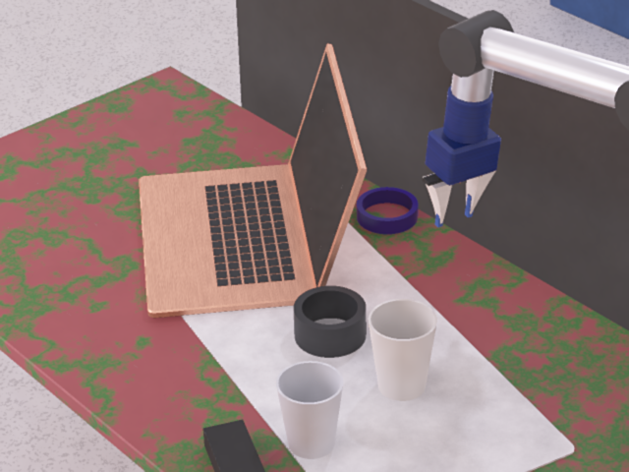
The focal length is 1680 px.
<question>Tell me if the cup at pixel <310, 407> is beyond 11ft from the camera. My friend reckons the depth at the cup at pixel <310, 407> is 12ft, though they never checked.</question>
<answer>no</answer>
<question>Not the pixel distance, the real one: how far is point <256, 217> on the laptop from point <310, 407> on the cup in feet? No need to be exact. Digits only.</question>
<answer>2</answer>
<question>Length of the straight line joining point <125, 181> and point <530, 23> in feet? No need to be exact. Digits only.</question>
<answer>7</answer>
